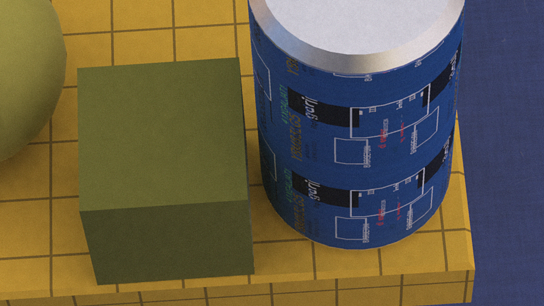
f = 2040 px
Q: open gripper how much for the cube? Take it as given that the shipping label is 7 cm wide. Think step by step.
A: Depth ≈ 65.3 cm
Edge pixels: (79, 177), (248, 165)
Size in pixels = sqrt((248 - 79)^2 + (177 - 165)^2) = 169 px
Actual size = depth * size in pixels / focal length = 65.3 * 169 / 2040 = 5.4 cm
